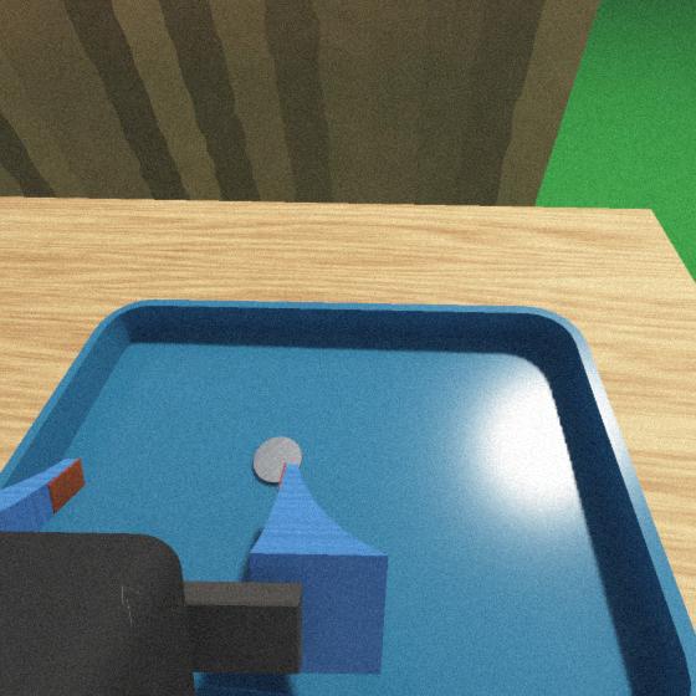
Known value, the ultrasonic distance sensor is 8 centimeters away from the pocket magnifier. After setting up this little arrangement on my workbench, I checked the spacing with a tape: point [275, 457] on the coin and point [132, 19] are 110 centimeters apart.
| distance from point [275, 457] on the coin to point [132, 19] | 110 centimeters |
